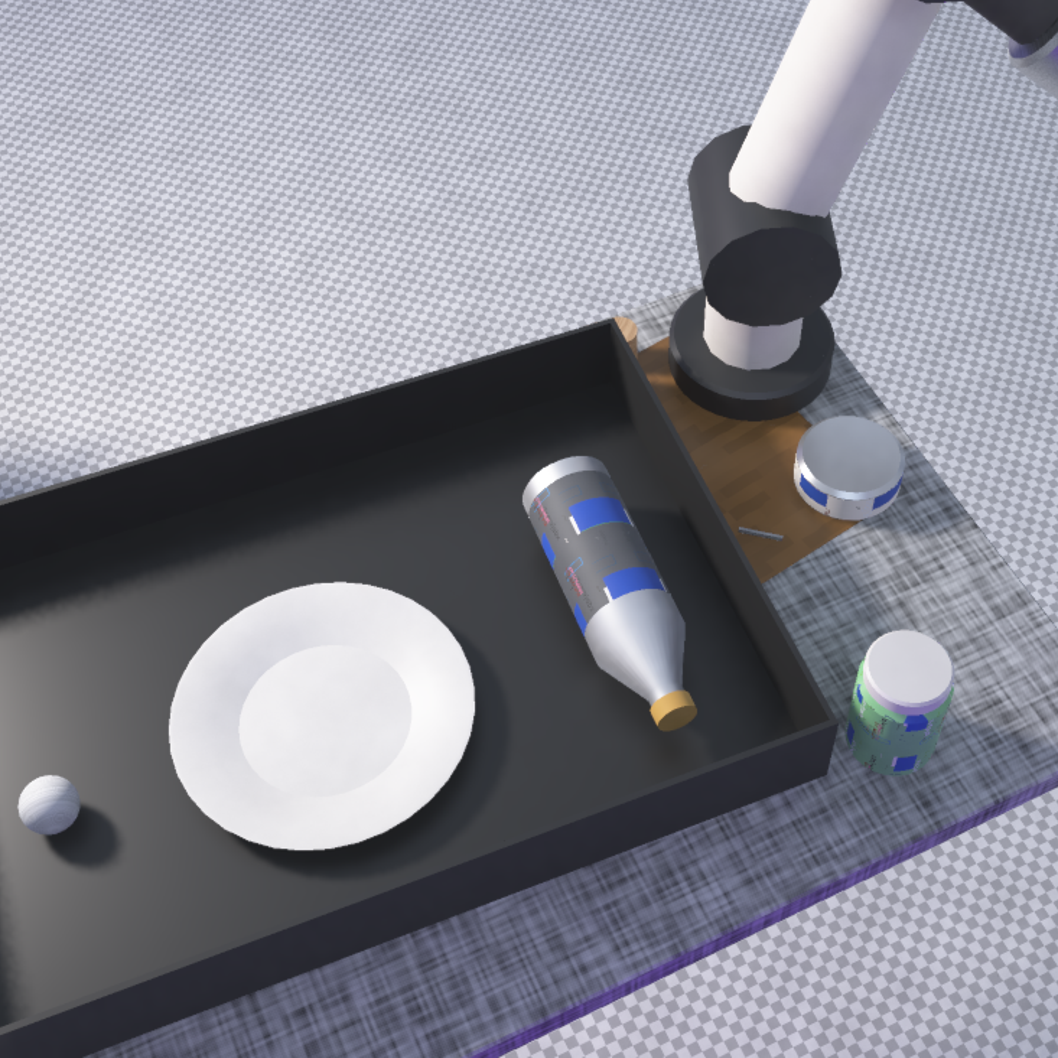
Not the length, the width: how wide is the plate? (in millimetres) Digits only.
215
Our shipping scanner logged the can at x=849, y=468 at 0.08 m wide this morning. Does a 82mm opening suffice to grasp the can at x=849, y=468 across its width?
yes
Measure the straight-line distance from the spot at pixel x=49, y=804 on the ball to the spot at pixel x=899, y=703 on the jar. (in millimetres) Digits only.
546
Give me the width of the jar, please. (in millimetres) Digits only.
59
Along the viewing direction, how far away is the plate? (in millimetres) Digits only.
1086
